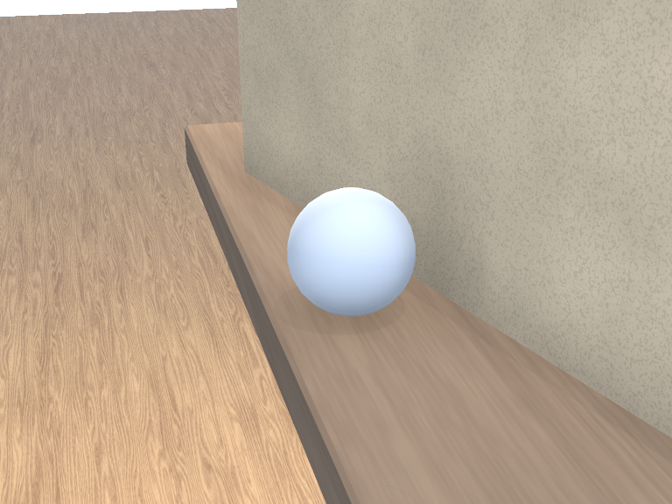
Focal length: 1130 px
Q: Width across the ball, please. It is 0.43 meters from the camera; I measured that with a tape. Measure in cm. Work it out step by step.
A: Depth = 43.0 cm (your figure)
Edge pixels: (306, 296), (396, 206)
Apparent size = √((396 − 306)² + (296 − 206)²) = 127 px
Real size = depth × apparent size ÷ focal length = 43.0 × 127 ÷ 1130 = 4.8 cm
